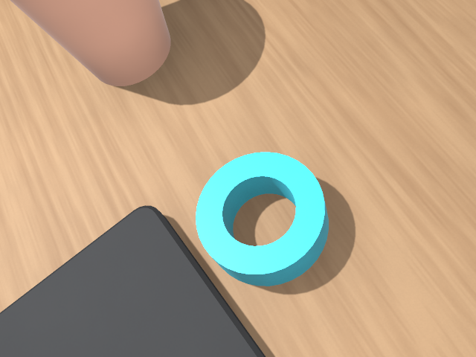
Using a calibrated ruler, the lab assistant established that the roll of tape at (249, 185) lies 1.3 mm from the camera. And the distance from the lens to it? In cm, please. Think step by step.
1.3 mm can't be right, so I'll go by the picture.
Real size ≈ 5.9 cm
Edge pixels: (217, 170), (311, 265)
Apparent size = √((311 - 217)² + (265 - 170)²) = 134 px
Focal length ≈ 530 px
Depth = focal length · real size / apparent size = 530 · 5.9 / 134 = 23.3 cm
